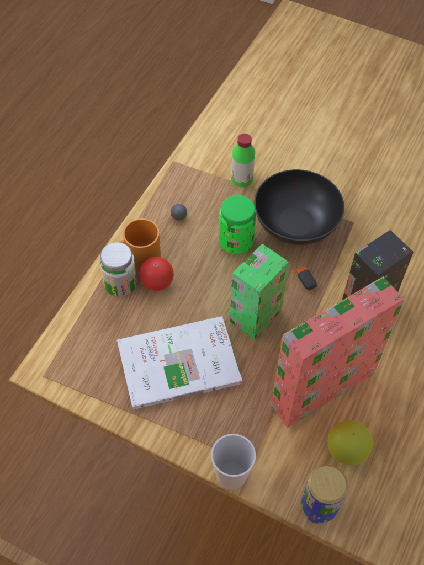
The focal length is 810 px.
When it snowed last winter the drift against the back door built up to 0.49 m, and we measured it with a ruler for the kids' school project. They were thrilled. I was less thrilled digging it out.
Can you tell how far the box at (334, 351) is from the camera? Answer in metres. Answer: about 1.33 m
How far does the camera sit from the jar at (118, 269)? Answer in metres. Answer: about 1.57 m
